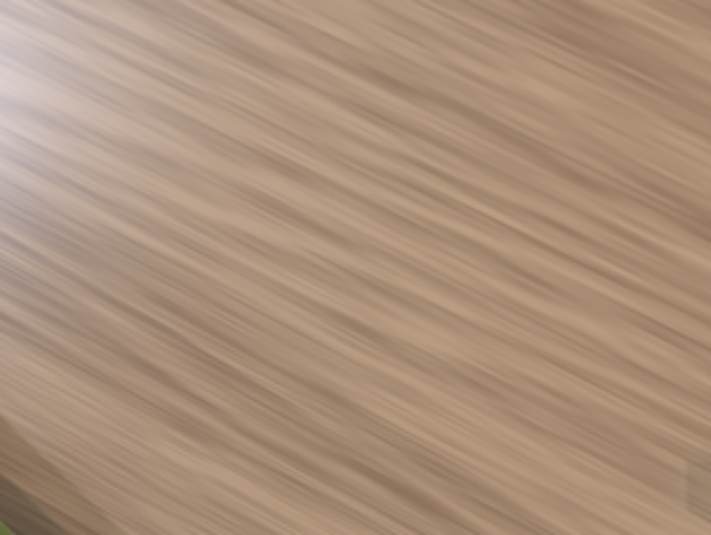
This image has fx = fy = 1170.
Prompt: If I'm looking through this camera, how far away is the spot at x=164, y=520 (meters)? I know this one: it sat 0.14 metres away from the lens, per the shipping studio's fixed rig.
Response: The answer is 0.14 metres.

